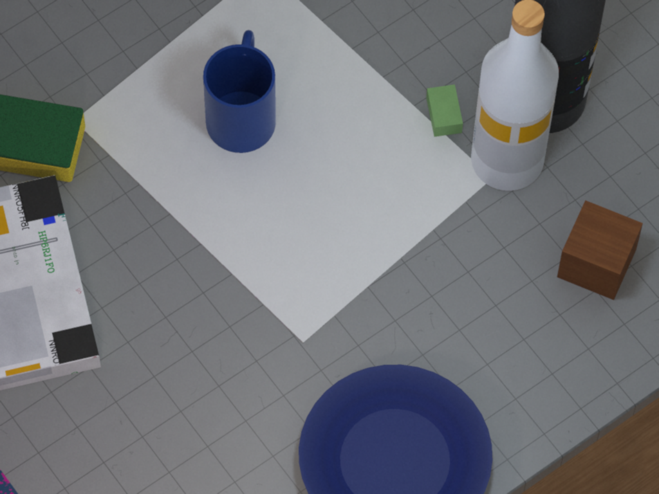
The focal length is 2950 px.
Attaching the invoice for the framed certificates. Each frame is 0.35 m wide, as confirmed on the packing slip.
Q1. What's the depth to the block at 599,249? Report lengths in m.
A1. Approx. 2.95 m

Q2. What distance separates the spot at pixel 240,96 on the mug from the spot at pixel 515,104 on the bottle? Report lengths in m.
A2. Approx. 0.34 m

